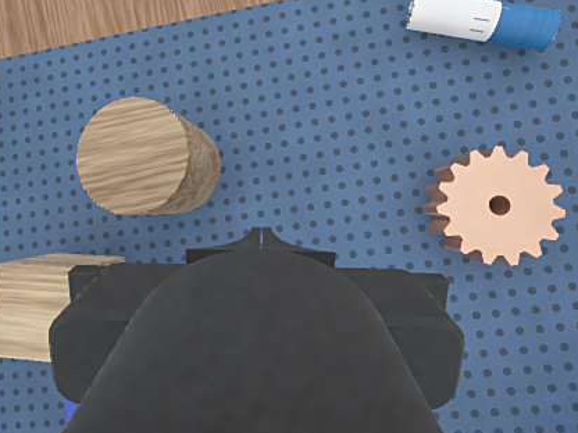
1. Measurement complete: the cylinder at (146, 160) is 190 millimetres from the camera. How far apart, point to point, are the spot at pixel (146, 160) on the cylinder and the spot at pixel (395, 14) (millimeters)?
I get 191 millimetres.
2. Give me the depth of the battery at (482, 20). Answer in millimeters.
214 millimetres.
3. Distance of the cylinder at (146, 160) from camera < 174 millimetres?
no
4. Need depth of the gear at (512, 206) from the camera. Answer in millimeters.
The camera is 208 millimetres from the gear at (512, 206).
